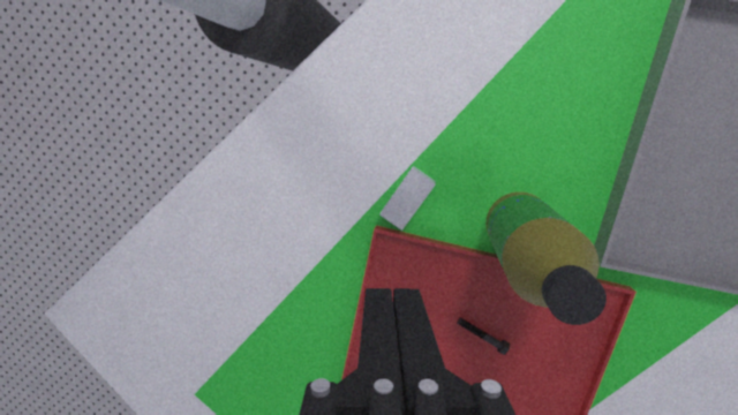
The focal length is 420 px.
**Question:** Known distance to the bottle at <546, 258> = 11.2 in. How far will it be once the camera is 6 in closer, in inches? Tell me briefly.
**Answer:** That would be 5.2 in.

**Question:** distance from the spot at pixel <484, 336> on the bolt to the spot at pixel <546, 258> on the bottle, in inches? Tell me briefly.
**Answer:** It comes to 8 in.

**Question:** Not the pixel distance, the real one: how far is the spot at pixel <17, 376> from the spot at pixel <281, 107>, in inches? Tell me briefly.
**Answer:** 84.1 in

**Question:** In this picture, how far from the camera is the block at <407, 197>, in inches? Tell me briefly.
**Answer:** The camera is 17 in from the block at <407, 197>.

